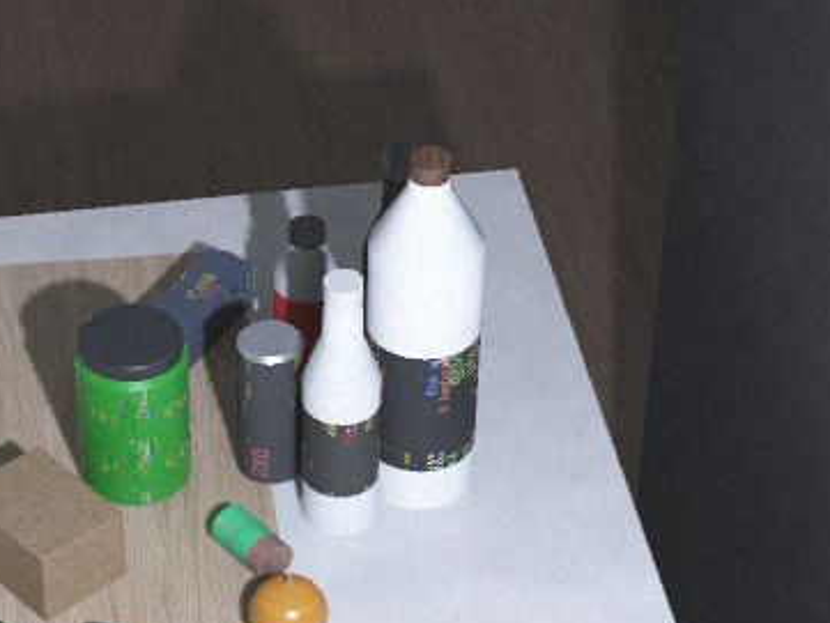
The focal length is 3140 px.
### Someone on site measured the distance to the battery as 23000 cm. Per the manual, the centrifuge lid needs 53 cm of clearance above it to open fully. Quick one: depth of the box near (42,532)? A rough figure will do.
Approximately 239 cm

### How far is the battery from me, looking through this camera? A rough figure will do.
That 23000 cm doesn't fit this picture. I'd estimate 242 cm.

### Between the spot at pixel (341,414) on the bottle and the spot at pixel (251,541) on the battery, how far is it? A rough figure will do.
Approximately 12 cm

